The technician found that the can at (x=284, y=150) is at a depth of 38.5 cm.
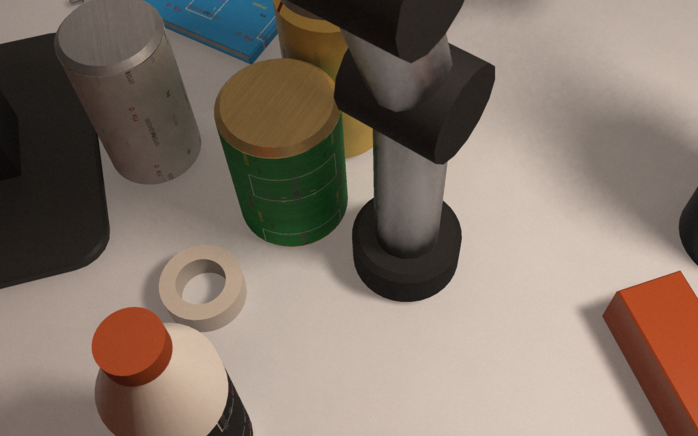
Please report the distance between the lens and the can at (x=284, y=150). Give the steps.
Distance from the camera ≈ 38.5 cm, as given
Answer: 38.5 cm
